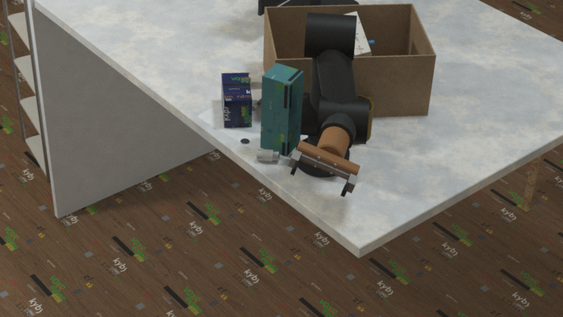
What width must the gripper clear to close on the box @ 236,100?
I'd say 0.07 m.
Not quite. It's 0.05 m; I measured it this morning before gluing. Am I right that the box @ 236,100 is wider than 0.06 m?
nope
